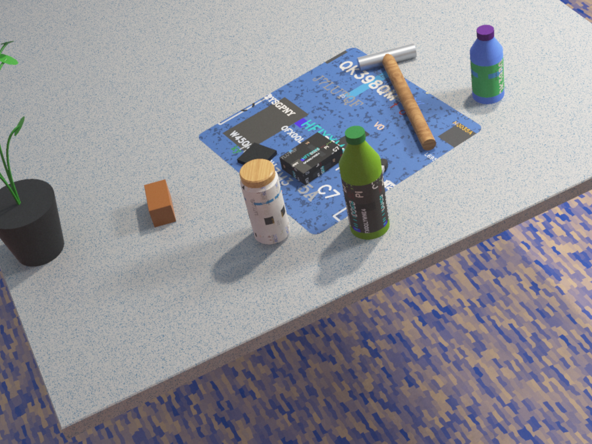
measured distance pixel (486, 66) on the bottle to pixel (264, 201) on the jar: 0.48 m
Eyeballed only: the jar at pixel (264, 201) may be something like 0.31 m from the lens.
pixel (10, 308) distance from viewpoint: 2.82 m
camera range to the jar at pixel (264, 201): 1.65 m
